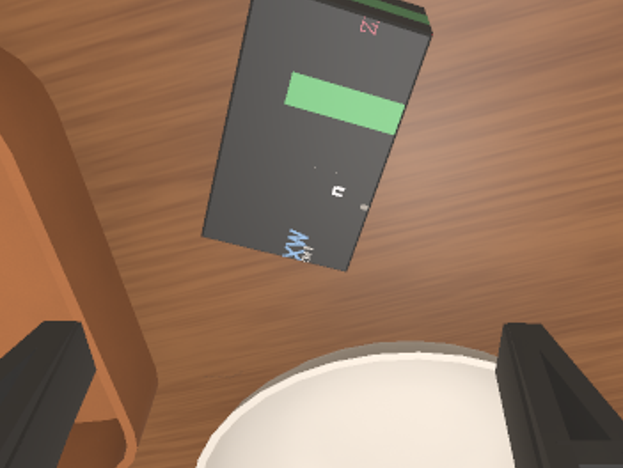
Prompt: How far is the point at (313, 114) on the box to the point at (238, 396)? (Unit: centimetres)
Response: 14.1 cm.

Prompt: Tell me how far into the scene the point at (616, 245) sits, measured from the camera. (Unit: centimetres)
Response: 23.4 cm.

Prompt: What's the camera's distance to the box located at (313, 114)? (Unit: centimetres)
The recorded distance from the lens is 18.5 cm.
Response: 18.5 cm.

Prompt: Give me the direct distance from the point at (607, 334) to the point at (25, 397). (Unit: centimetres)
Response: 22.5 cm.

